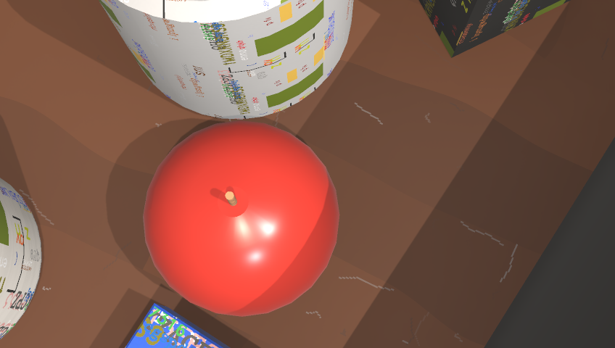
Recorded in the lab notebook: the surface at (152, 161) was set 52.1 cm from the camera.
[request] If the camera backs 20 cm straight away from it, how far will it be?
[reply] Going by the figure you gave, it's 72.1 cm.
